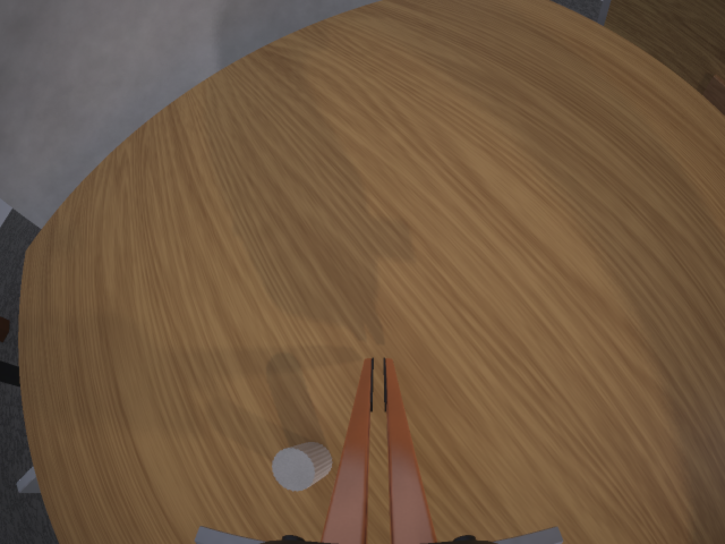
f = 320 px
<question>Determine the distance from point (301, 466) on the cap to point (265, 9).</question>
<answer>0.541 meters</answer>
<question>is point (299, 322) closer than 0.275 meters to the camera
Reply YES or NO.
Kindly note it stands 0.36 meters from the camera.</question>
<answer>NO</answer>
